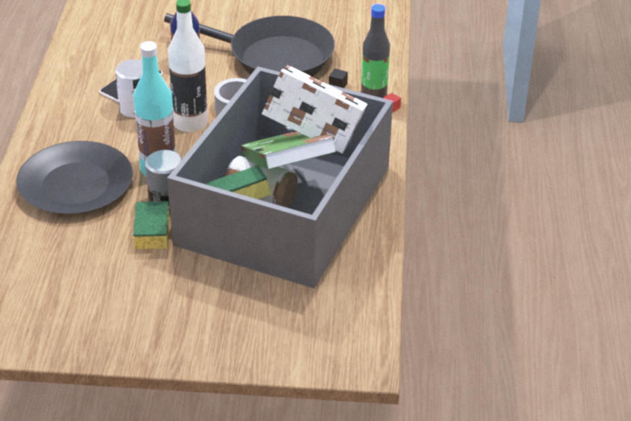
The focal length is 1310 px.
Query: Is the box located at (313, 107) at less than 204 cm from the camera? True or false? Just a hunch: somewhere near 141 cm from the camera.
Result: False.
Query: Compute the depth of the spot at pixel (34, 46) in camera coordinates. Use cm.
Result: 448 cm.
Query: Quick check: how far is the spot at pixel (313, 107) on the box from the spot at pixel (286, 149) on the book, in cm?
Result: 12 cm.
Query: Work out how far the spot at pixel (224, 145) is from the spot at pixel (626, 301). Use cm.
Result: 144 cm.
